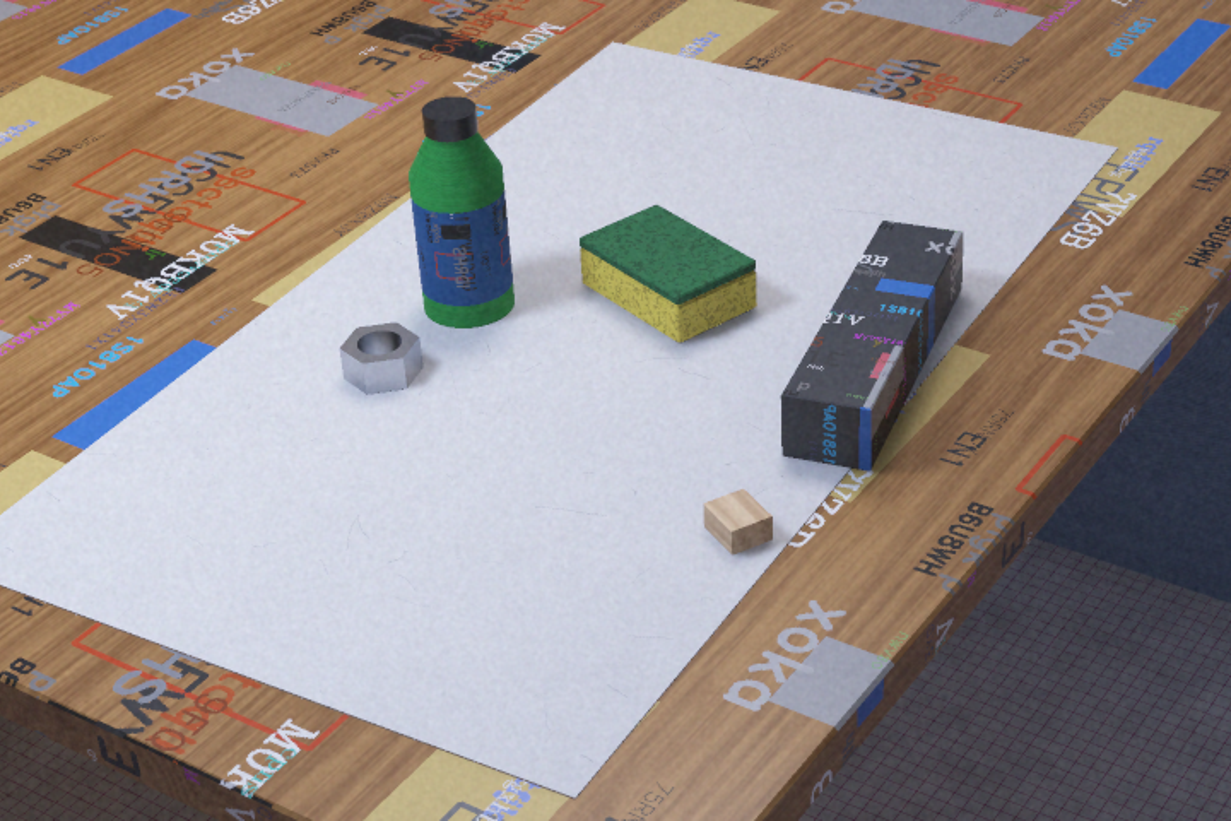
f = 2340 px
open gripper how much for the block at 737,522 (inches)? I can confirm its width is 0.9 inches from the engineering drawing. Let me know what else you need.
0.9

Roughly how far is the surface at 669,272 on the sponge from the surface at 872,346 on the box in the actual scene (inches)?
4.5

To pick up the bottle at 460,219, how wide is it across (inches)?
1.6

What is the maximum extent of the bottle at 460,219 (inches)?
4.2

